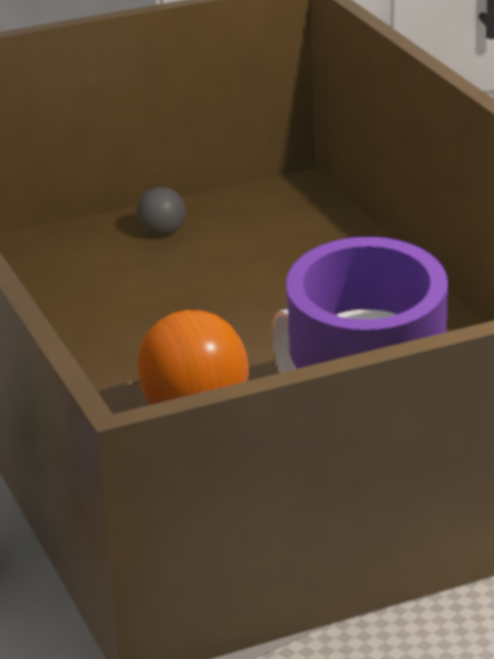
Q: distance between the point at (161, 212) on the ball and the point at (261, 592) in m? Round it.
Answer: 0.53 m.
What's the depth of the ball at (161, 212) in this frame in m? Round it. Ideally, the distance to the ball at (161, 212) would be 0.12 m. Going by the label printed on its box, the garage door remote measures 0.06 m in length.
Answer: 1.54 m.
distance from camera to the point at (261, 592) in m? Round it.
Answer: 1.08 m.
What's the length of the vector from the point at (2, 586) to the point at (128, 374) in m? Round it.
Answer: 0.26 m.
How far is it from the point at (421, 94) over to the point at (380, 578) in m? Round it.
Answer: 0.46 m.
